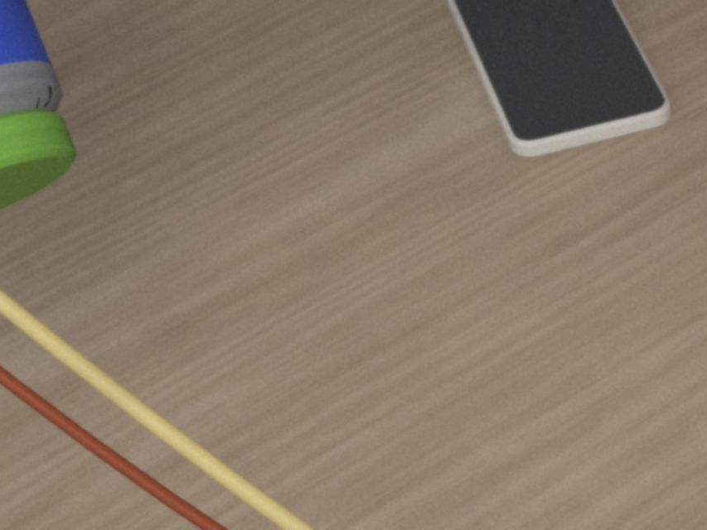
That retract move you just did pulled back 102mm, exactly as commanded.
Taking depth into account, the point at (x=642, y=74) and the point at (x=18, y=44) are 430mm apart.
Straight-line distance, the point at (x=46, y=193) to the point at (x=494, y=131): 192mm.
